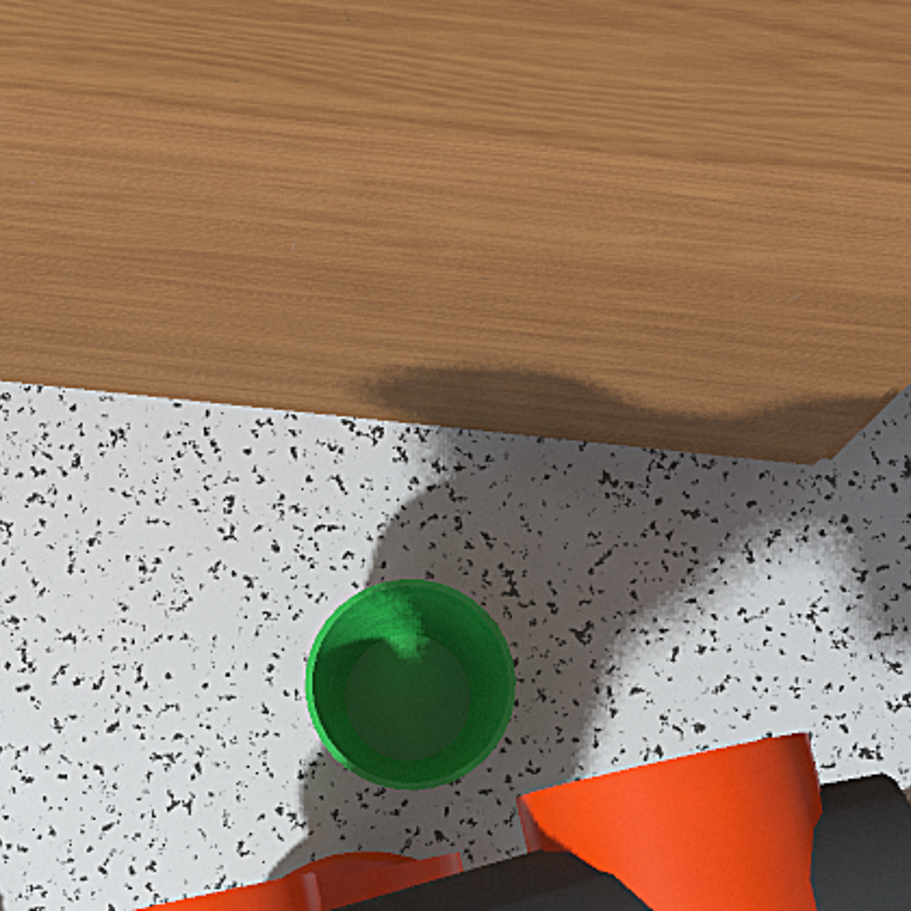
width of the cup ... 0.3 feet.
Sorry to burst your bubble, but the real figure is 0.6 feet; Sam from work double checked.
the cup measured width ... 0.6 feet.
